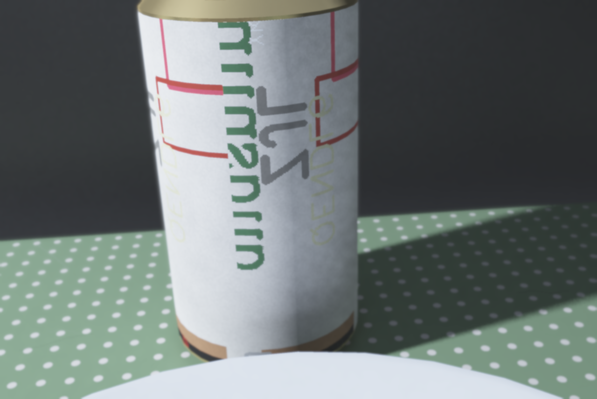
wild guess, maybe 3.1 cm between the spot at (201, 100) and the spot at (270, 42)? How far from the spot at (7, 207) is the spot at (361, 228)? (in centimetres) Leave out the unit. 18.9
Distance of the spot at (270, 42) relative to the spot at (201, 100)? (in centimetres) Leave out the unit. 2.5
